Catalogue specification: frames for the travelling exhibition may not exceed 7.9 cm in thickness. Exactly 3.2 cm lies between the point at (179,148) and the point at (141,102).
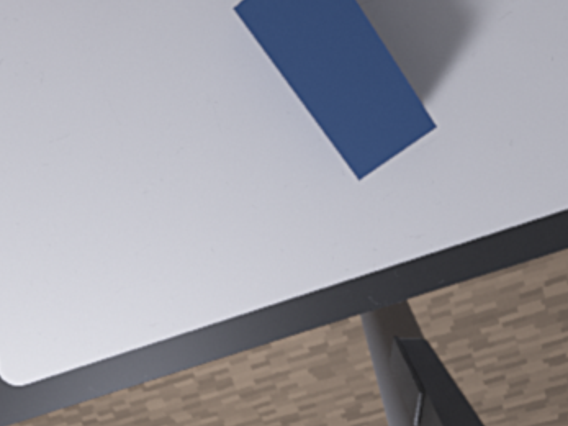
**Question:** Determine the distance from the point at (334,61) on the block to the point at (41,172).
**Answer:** 18.2 cm

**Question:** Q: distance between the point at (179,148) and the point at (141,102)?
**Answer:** 3.2 cm

